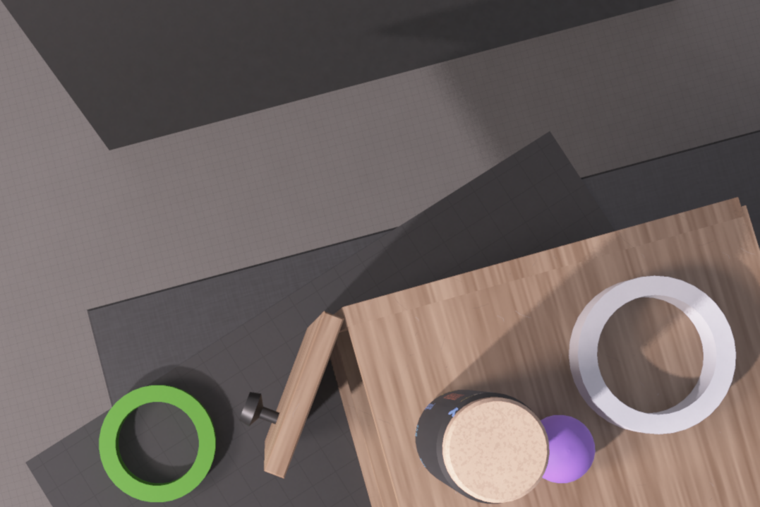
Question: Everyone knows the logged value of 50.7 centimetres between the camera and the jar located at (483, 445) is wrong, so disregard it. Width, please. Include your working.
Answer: Distance from the camera ≈ 70.2 cm
Opposite edges: (455, 489), (511, 396)
Apparent span = √((511 - 455)² + (489 - 396)²) = 109 px
Focal length ≈ 1270 px
True span = distance from the camera · apparent span / focal length = 70.2 · 109 / 1270 = 6.0 cm
